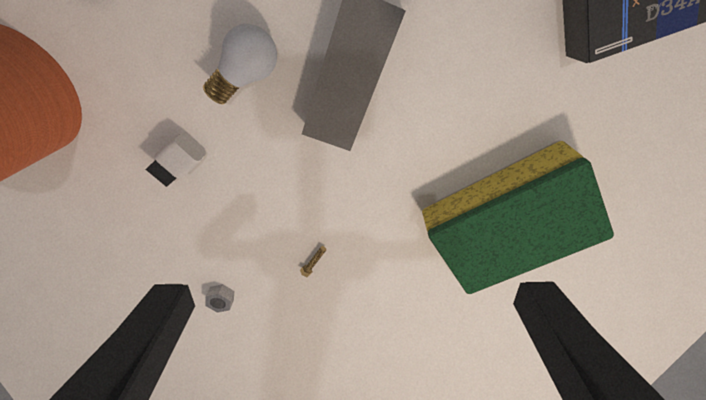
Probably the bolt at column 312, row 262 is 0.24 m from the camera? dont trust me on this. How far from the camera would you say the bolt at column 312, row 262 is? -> 0.25 m
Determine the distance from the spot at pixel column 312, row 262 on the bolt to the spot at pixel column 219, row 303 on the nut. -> 0.09 m
